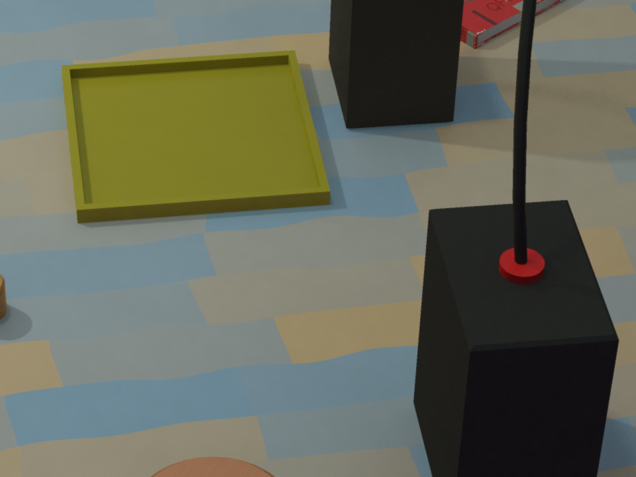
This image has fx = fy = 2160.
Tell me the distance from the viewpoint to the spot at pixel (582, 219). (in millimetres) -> Approximately 1309 mm
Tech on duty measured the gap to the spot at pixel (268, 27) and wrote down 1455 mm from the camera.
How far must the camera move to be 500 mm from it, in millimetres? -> 955 mm
